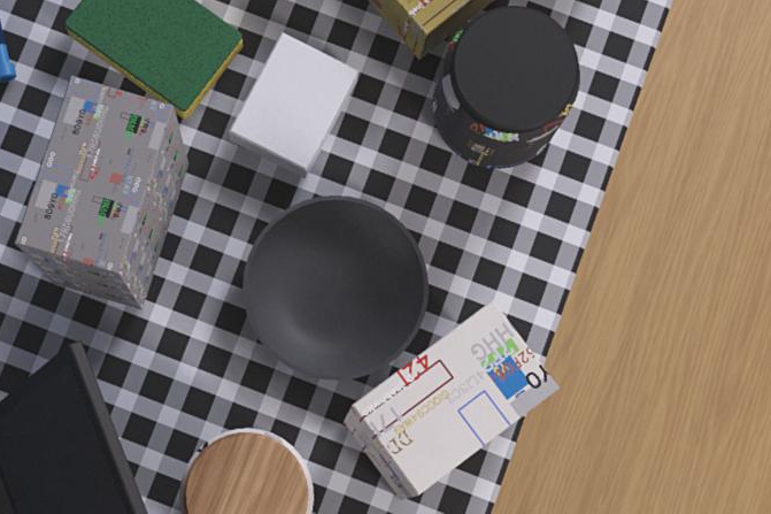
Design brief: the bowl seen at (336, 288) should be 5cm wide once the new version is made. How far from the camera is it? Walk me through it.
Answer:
True size ≈ 12.2 cm
Endpoints: (270, 222), (400, 352)
Apparent size = sqrt((400 - 270)^2 + (352 - 222)^2) = 184 px
Focal length ≈ 1840 px
Depth = focal length * true size / apparent size = 1840 * 12.2 / 184 = 122.0 cm
